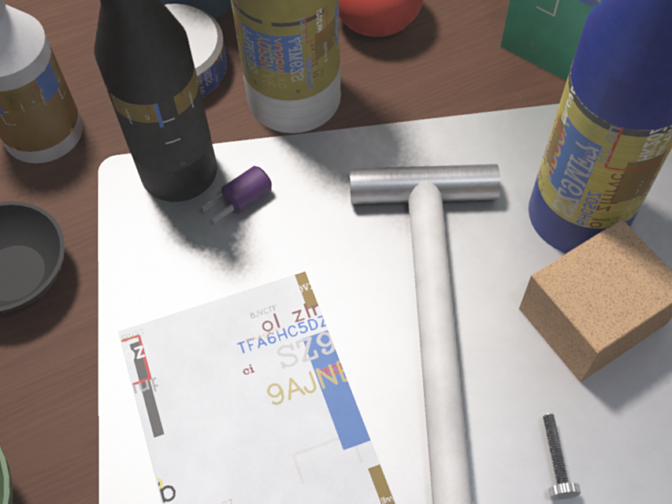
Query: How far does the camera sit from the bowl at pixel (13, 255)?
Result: 648 mm.
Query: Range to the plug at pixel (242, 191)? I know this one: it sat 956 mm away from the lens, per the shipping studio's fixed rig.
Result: 956 mm.
